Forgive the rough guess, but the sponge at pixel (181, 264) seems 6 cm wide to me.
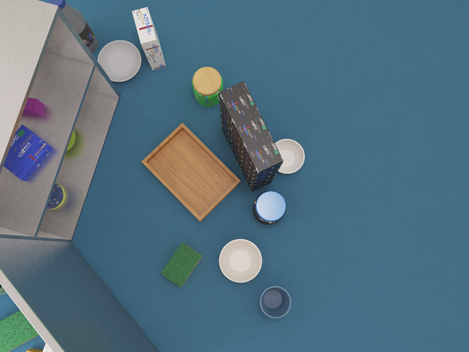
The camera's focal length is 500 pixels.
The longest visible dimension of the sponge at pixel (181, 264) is 9 cm.
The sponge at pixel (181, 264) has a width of 5.9 cm.
